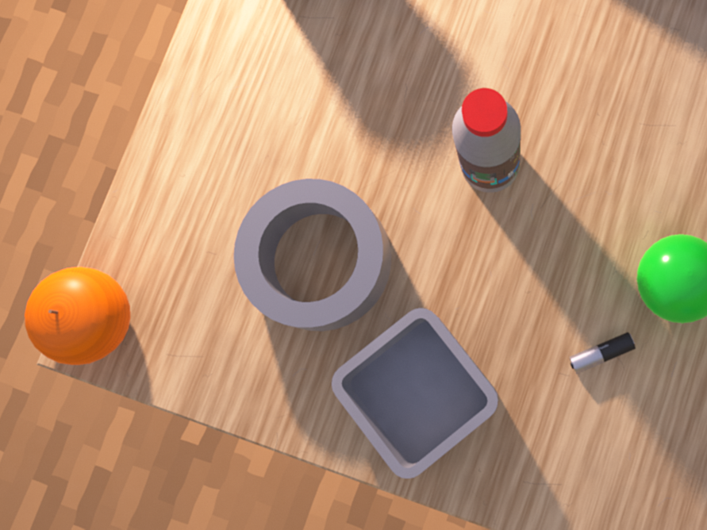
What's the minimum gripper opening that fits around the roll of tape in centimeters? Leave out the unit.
11.9
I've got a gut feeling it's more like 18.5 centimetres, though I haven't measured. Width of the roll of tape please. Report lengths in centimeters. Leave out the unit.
11.9
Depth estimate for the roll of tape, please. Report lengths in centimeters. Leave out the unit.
71.9
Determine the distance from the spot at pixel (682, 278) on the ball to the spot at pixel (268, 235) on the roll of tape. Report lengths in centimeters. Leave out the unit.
31.5
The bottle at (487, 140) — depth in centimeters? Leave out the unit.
62.8
